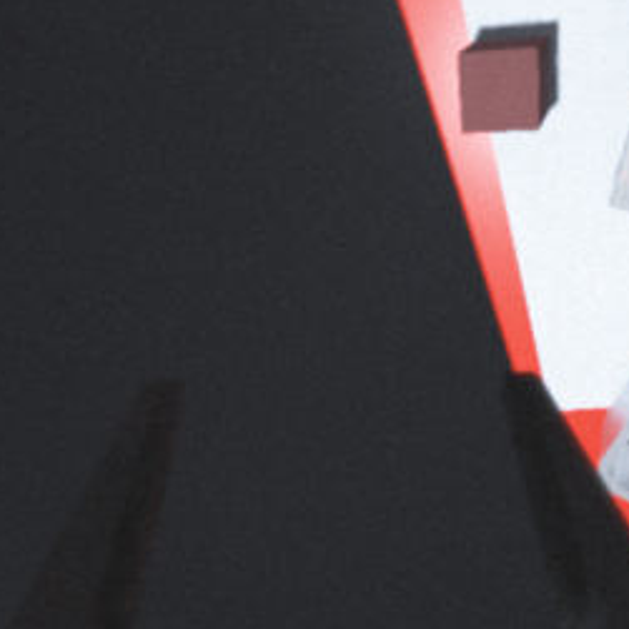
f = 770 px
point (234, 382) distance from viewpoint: 137.6 cm
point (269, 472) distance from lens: 144.4 cm
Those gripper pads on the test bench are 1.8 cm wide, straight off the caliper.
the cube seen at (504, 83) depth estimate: 25.1 cm
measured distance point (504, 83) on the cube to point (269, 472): 125.9 cm
